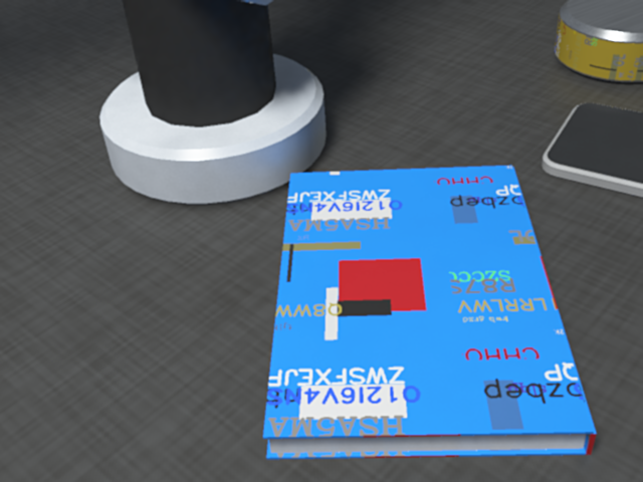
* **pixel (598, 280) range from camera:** 0.352 m.
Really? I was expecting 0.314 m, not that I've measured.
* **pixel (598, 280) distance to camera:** 0.352 m.
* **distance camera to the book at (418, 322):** 0.319 m.
